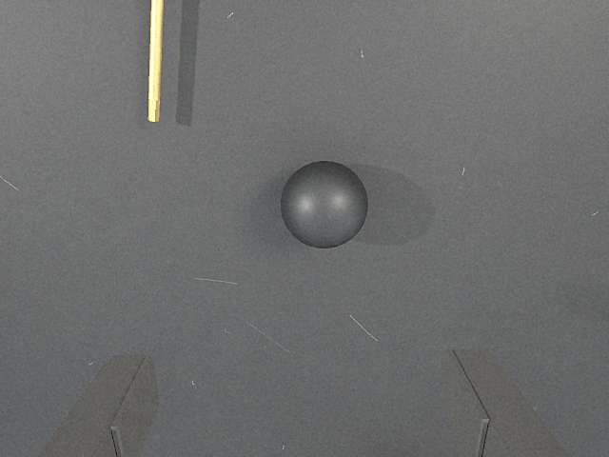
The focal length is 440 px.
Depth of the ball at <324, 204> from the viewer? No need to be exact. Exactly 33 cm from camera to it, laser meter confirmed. 33 cm
